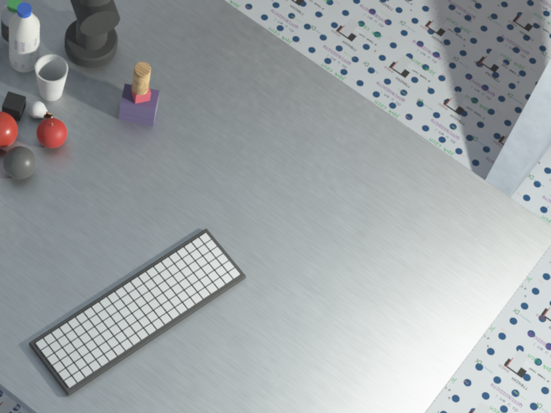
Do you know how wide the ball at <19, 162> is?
That'd be about 6 cm.
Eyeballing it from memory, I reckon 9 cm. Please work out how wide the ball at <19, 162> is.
I'd estimate 6 cm.
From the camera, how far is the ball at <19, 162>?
Looks like 318 cm.
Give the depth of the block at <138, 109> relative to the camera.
Close to 327 cm.
